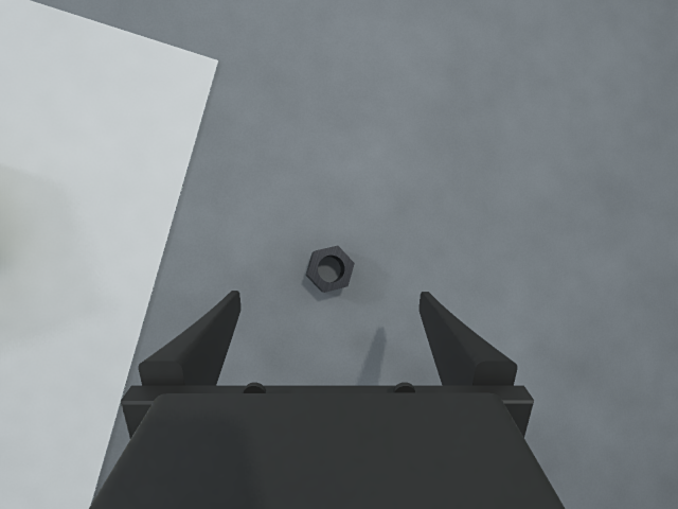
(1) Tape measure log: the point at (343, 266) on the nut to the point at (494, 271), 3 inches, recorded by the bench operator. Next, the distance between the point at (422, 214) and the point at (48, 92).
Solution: ~6 inches.
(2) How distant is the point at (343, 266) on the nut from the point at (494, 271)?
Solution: 3 inches.
